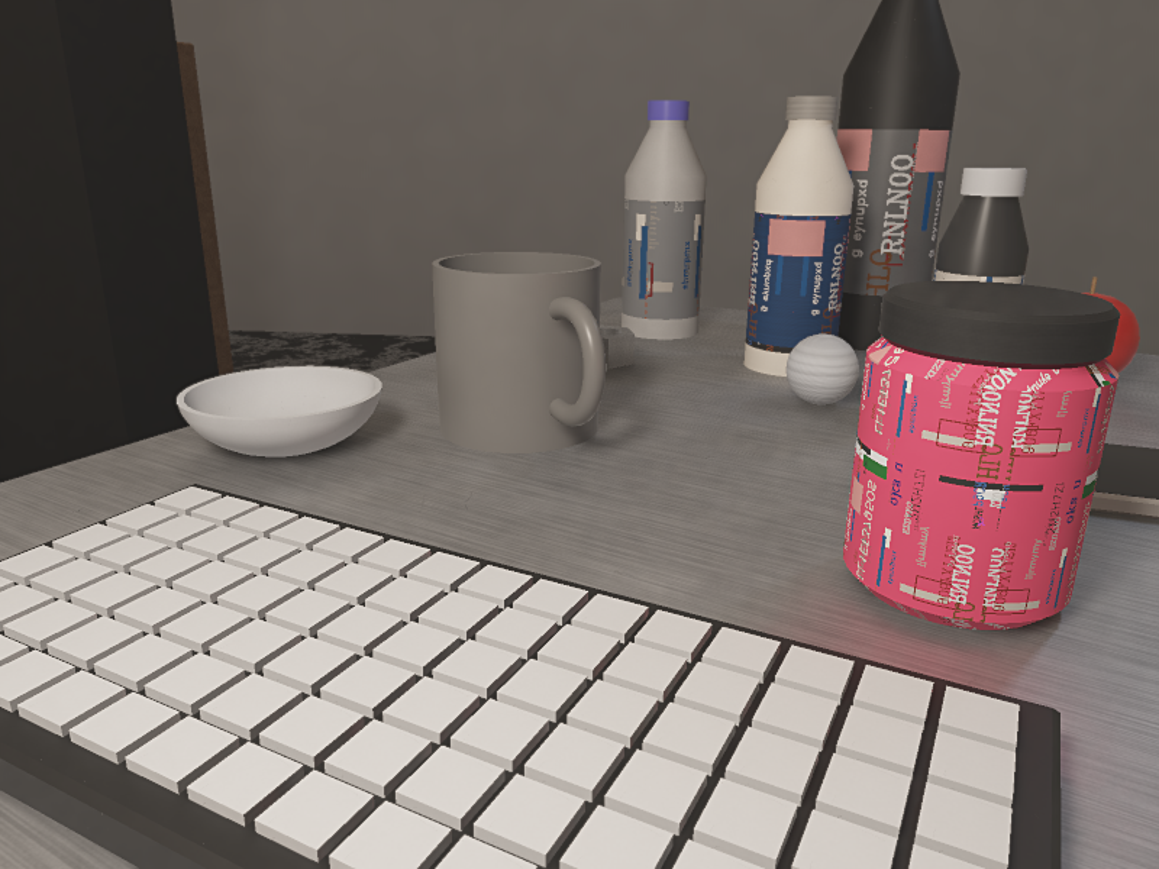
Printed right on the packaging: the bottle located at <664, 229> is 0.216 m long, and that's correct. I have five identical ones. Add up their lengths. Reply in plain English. It works out to 1.08 m.
